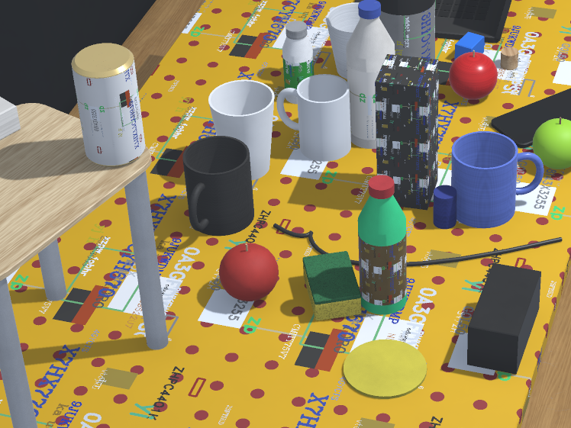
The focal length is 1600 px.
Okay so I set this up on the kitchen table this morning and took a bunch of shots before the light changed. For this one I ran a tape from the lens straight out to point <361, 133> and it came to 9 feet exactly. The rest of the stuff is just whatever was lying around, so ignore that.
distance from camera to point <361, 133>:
9 feet
